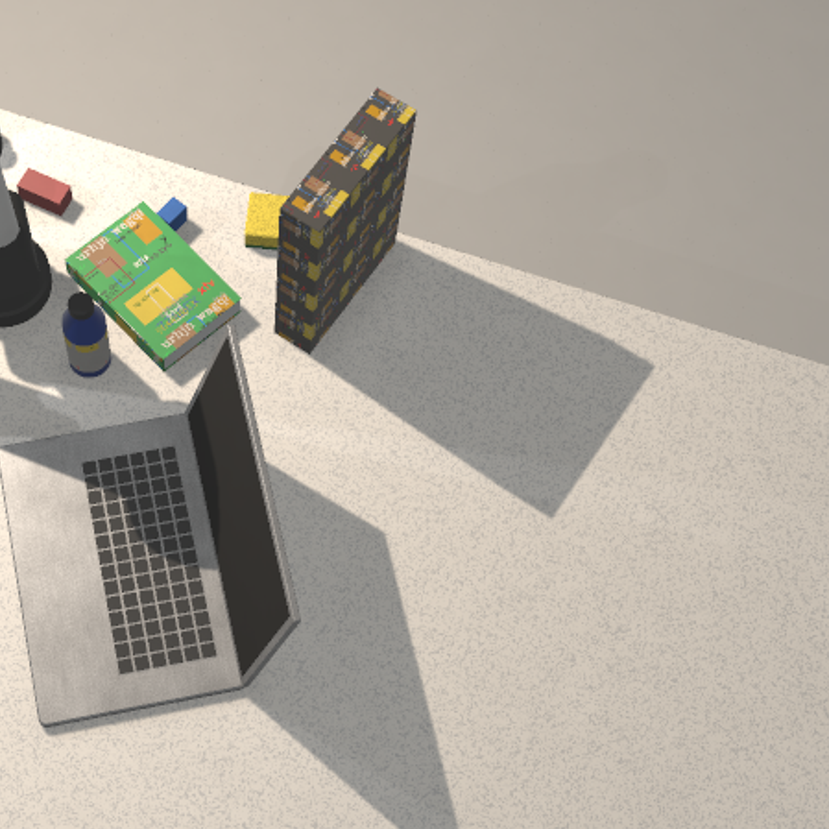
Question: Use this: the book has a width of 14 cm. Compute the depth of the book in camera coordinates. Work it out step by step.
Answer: True size = 14.0 cm (given)
Opposite edges: (115, 322), (192, 247)
Size in the image = √((192 − 115)² + (322 − 247)²) = 107 px
Focal length ≈ 1750 px
Depth = focal length × true size / size in the image = 1750 × 14.0 / 107 = 229.0 cm
